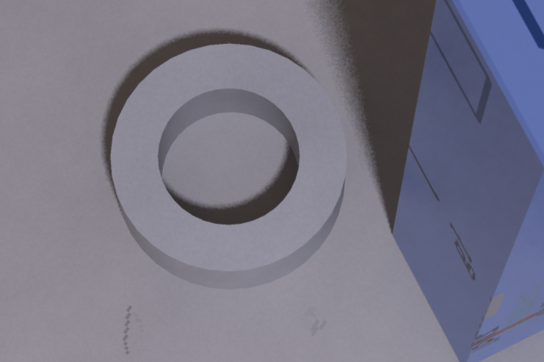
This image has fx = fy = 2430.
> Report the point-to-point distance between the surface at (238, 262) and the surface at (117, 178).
I get 3.4 centimetres.
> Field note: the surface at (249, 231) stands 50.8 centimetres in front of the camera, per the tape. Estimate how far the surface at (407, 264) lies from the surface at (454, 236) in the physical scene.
I get 6.9 centimetres.
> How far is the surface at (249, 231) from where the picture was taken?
50.8 centimetres from the camera.
